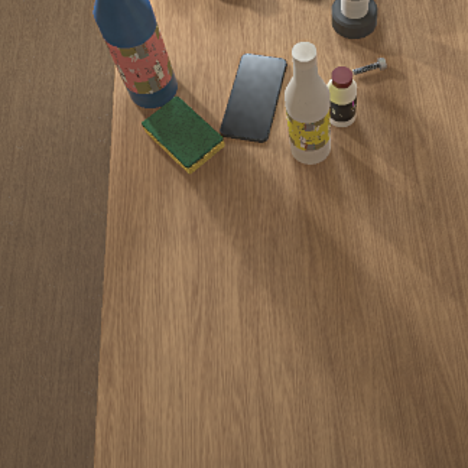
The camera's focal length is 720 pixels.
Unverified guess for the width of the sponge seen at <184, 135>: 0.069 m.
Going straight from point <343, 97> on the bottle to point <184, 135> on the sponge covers 0.24 m.
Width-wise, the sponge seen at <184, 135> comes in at 0.073 m.
